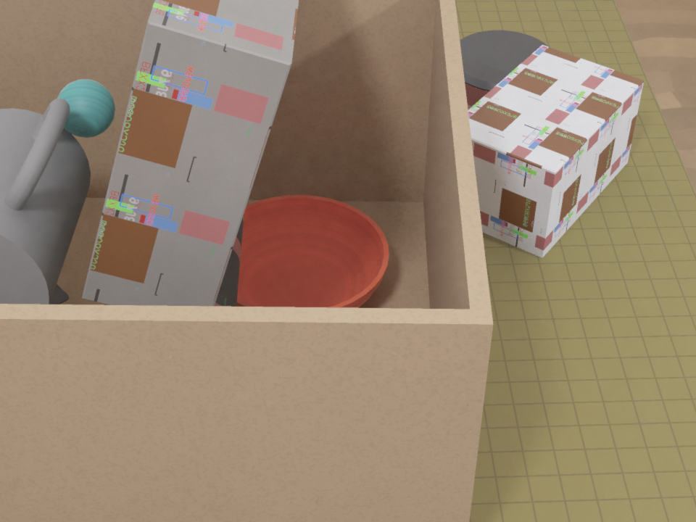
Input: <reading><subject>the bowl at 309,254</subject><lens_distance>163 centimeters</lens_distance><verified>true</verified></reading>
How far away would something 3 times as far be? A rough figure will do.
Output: That comes to 489 centimeters.
